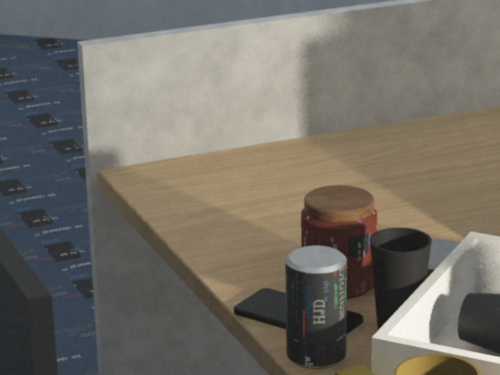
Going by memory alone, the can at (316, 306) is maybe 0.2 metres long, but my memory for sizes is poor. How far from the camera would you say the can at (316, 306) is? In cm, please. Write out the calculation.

Actual span ≈ 13.4 cm
Edges: (316, 246), (316, 368)
Apparent span = 368 − 246 = 122 px
Focal length ≈ 1840 px
Distance from the camera = focal length × actual span ÷ apparent span = 1840 × 13.4 ÷ 122 = 202.1 cm
